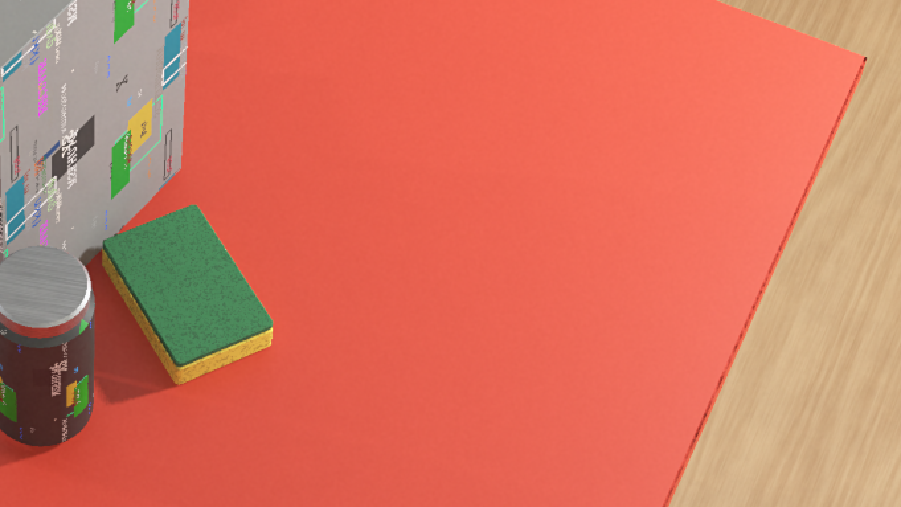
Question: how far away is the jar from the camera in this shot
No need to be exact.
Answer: Roughly 1.8 metres.

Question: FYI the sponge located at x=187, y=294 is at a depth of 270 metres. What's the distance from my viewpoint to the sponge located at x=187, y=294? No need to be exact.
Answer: About 1.9 metres, going by the photo. Is 270 metres a typo?

